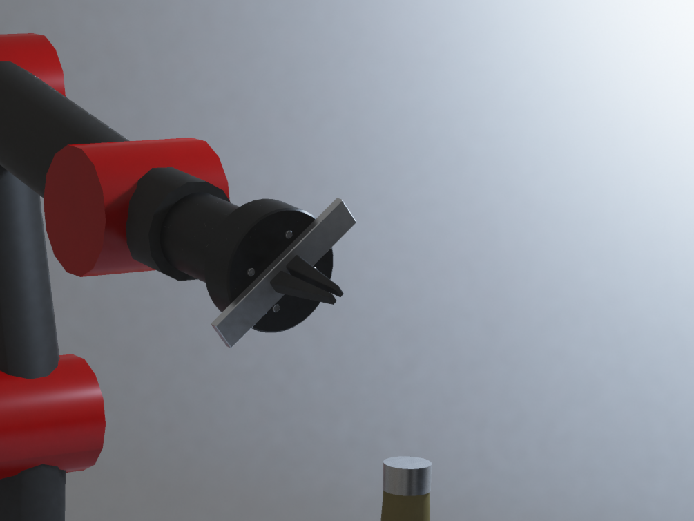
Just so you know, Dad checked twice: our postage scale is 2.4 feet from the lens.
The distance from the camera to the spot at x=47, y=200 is 5.9 feet.
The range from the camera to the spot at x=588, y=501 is 7.3 feet.
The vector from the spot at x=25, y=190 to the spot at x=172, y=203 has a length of 0.9 feet.
